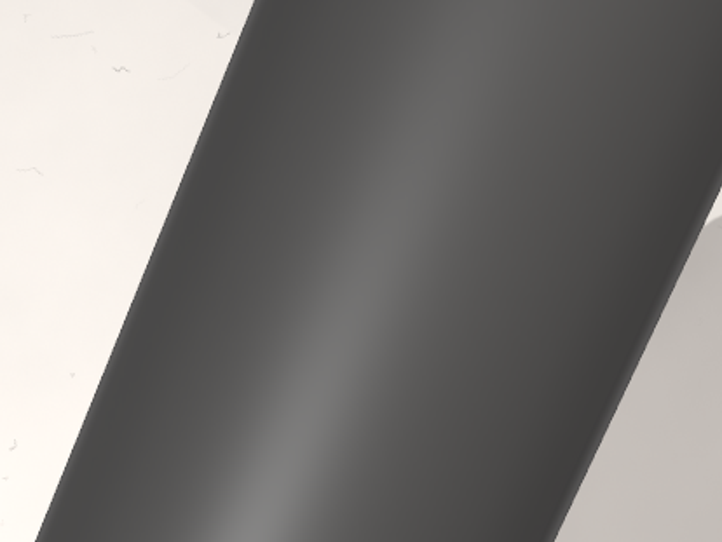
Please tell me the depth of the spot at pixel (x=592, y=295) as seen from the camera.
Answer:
about 10.3 in
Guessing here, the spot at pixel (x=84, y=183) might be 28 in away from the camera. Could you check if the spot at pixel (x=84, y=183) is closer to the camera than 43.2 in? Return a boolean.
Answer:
true
